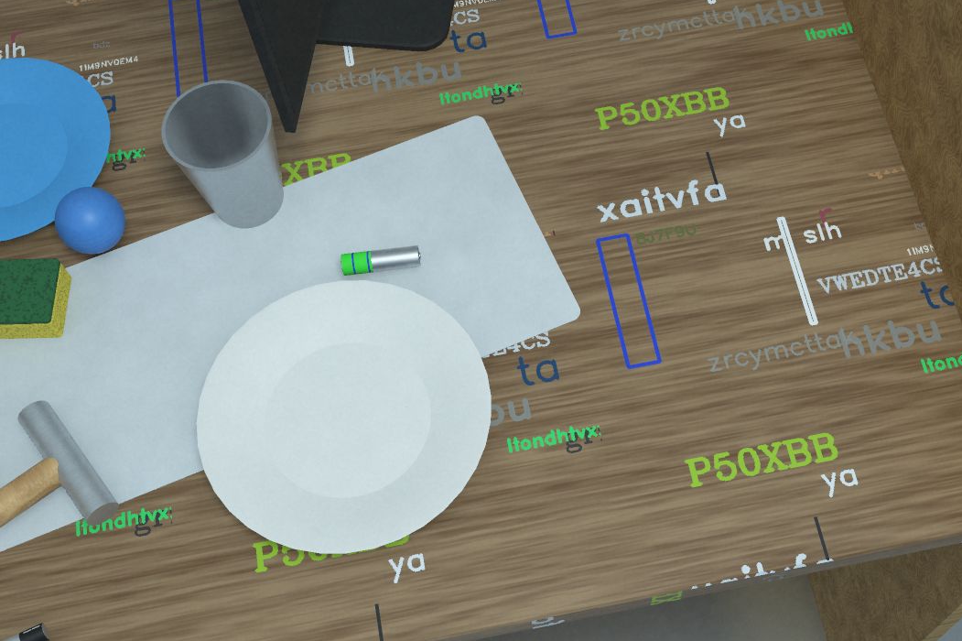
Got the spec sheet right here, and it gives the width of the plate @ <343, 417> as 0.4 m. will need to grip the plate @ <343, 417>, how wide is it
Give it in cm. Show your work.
Real size = 40.0 cm (your figure)
There's nothing to calculate: the width is 40.0 cm.
